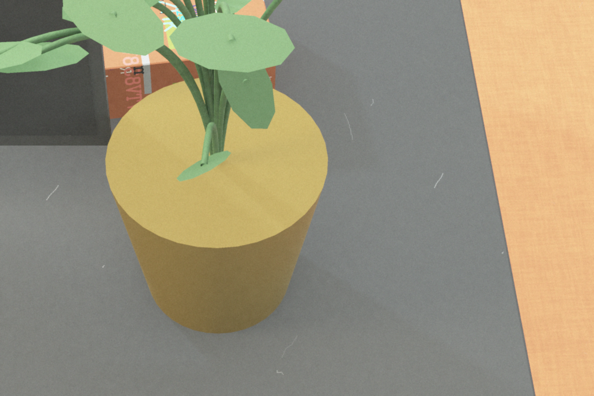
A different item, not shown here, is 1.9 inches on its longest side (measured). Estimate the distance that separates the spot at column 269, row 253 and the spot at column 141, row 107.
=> 5.3 inches
